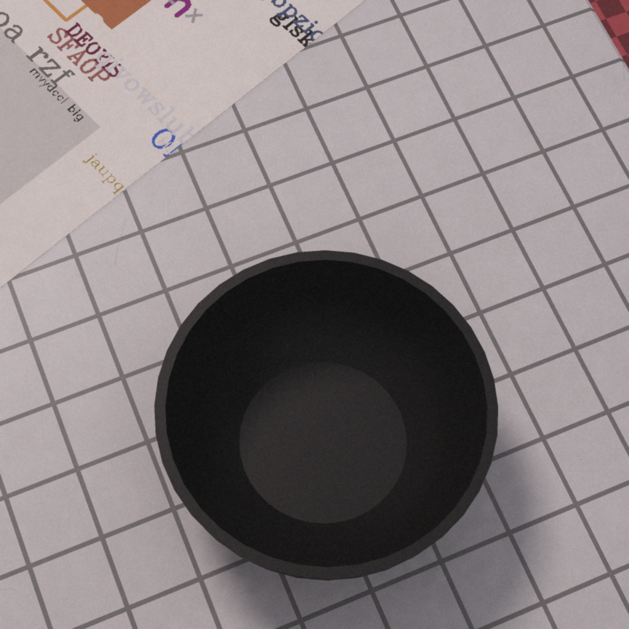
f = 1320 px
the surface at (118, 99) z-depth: 44 cm
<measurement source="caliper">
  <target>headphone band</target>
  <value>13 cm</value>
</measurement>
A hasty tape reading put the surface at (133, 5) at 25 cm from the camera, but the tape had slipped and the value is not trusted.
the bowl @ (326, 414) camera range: 39 cm
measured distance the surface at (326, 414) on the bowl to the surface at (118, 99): 13 cm
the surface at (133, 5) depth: 45 cm
